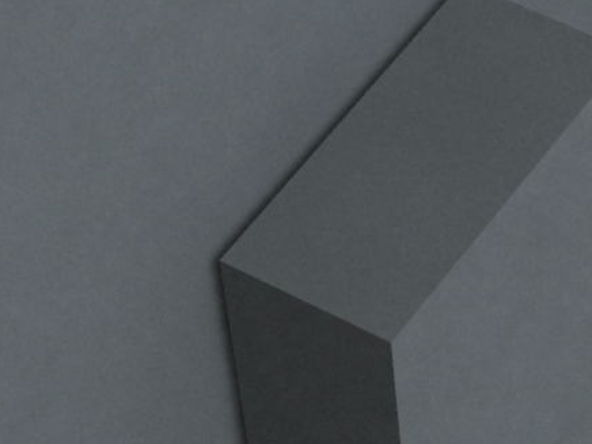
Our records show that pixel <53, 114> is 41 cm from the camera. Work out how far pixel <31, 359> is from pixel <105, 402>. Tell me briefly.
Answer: Straight line: 2.5 cm.
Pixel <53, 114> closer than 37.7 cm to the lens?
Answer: No
